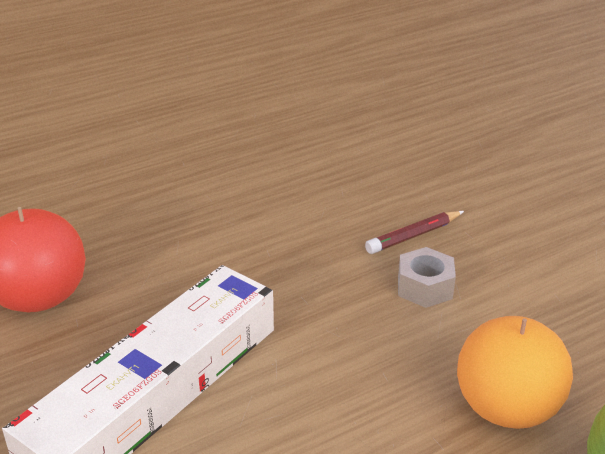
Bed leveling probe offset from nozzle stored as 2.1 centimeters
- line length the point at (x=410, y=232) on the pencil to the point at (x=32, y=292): 28.1 centimeters.
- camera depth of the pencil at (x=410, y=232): 67.4 centimeters.
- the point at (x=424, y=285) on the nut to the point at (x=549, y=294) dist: 9.6 centimeters.
